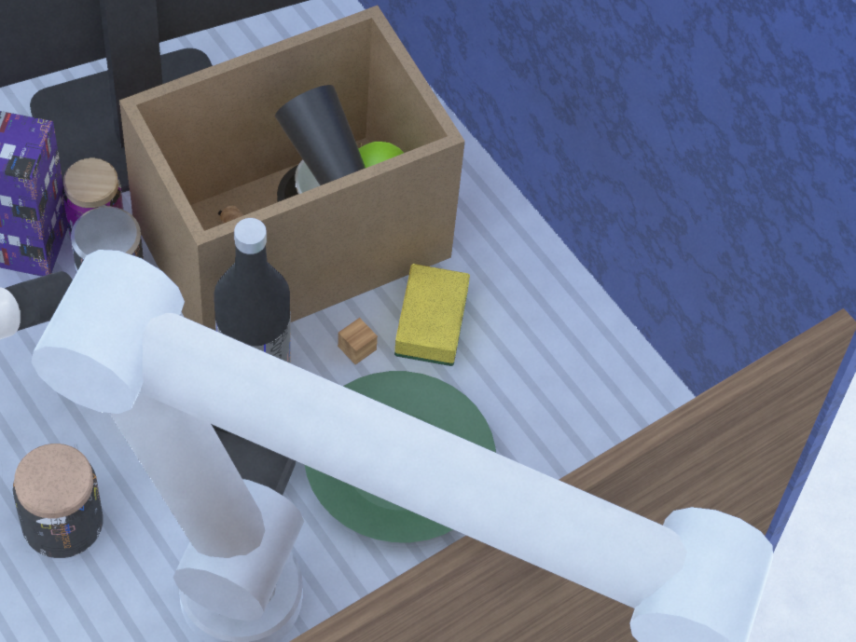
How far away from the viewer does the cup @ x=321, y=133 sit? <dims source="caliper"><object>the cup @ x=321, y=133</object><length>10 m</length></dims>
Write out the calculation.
10 m can't be right, so I'll go by the picture.
Physical size ~ 9.6 cm
Endpoints: (301, 94), (335, 179)
Size in pixels = sqrt((335 - 301)**2 + (179 - 94)**2) = 92 px
Focal length ~ 2070 px
Depth = focal length * physical size / size in pixels = 2070 * 9.6 / 92 = 216.0 cm
